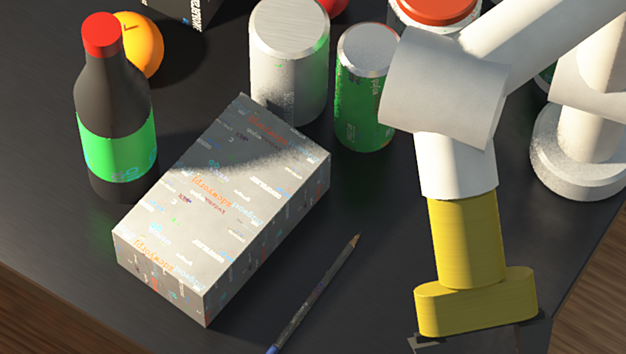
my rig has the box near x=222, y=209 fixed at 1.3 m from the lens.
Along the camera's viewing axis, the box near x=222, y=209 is 1.3 m out.
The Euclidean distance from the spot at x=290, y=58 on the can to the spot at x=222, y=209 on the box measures 0.1 m.
